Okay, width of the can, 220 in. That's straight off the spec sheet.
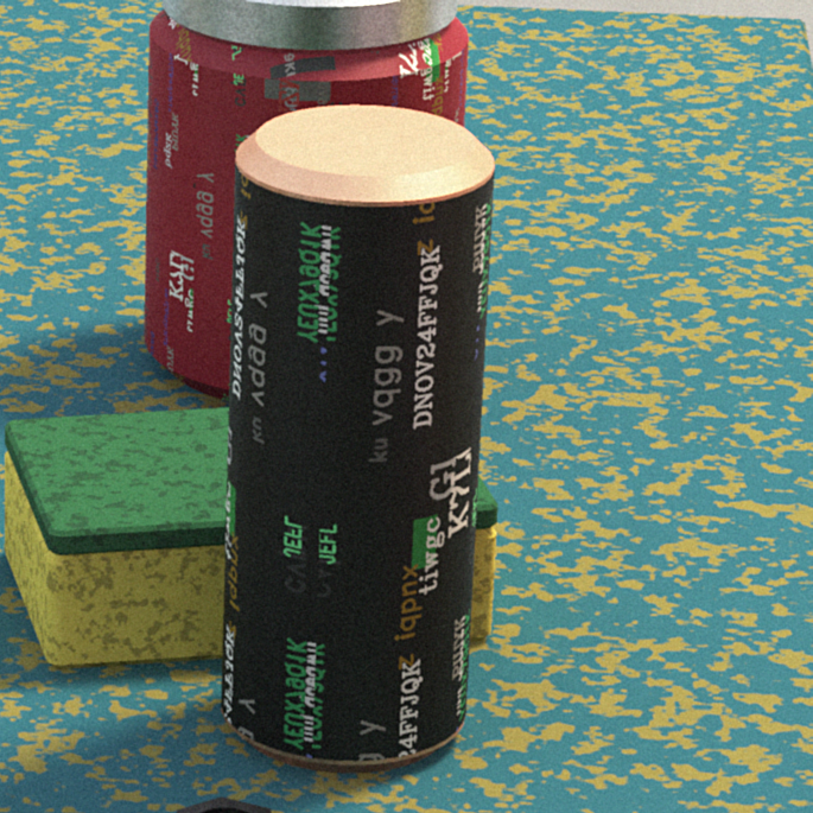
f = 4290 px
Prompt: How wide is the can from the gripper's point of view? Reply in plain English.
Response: I think there's been a mix-up: it looks like 2 in, not 220 in.

